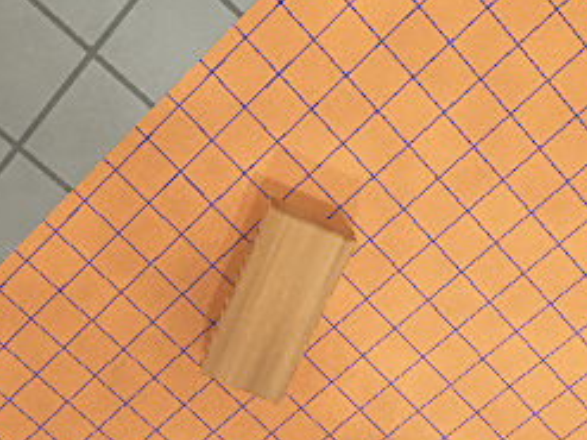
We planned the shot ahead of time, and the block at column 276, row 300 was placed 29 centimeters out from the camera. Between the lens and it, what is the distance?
29 centimeters

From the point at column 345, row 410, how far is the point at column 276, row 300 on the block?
6.3 centimeters

